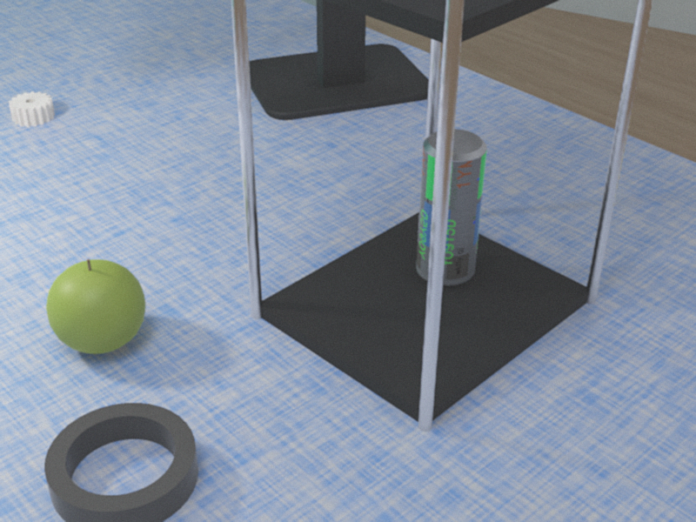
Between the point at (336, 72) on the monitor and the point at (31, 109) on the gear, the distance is 0.366 metres.
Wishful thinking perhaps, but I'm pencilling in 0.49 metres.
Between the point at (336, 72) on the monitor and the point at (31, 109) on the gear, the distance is 0.366 metres.
